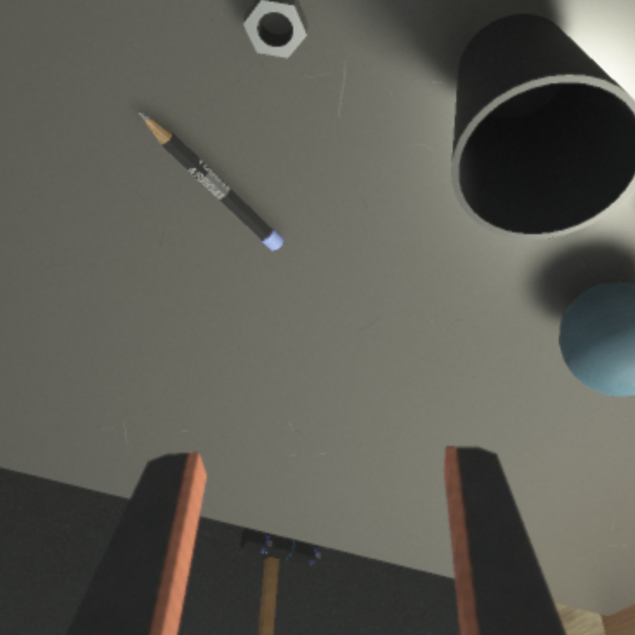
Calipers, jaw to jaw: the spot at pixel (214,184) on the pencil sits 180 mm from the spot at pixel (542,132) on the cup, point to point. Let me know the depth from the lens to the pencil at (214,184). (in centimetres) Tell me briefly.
That's 38.6 cm.
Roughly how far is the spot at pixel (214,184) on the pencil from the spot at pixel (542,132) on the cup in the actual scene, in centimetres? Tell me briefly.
18 cm
